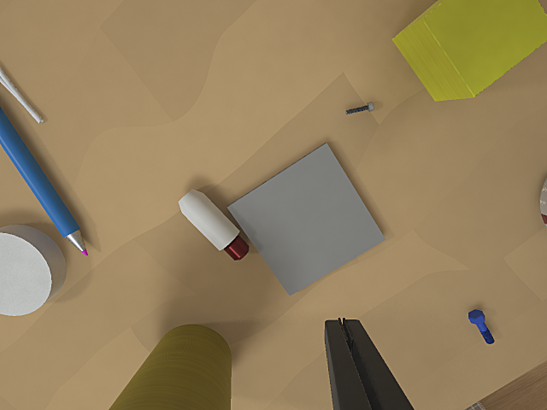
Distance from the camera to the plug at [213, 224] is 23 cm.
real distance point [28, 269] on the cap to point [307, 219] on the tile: 19 cm.
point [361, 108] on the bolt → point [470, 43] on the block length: 7 cm.
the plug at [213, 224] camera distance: 23 cm.
